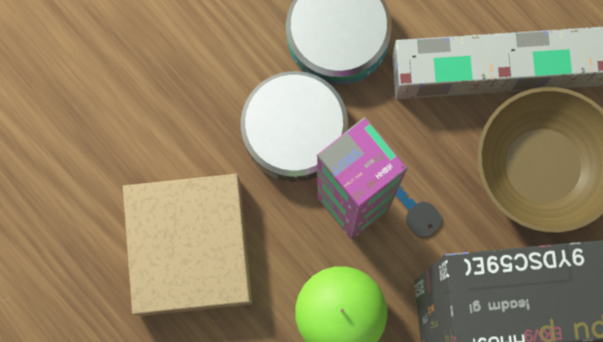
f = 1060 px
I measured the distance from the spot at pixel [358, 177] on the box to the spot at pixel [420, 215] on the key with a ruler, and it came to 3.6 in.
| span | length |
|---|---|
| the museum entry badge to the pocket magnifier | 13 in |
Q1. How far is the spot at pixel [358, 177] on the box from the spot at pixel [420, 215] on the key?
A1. 3.6 in

